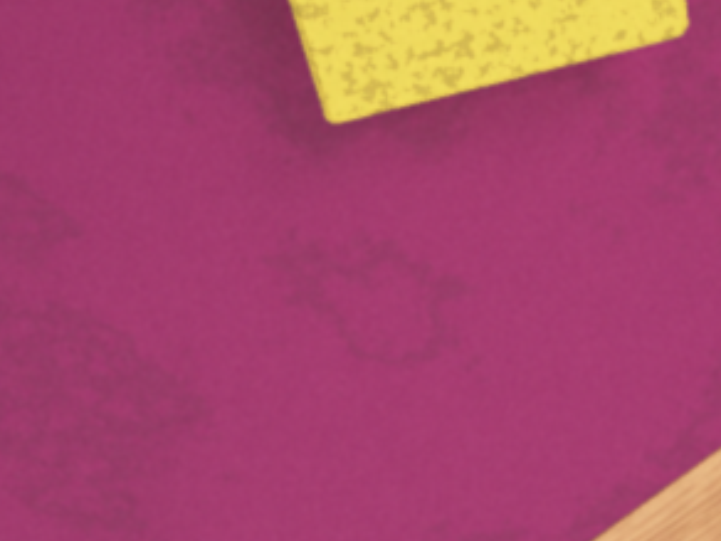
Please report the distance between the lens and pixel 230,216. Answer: 32.7 centimetres
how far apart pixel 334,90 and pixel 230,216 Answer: 7.5 centimetres
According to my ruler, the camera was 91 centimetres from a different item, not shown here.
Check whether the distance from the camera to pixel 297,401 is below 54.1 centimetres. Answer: yes
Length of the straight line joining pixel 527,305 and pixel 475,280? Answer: 2.2 centimetres
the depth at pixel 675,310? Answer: 35 centimetres
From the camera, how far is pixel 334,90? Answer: 27 centimetres
